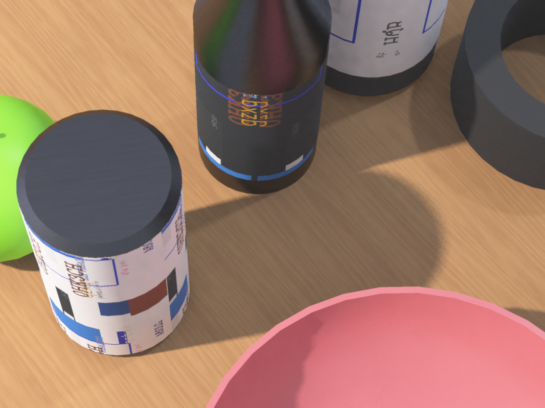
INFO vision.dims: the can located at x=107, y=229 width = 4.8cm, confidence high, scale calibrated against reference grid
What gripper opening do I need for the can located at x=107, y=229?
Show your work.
Real size = 4.8 cm, as given
Answer: 4.8 cm
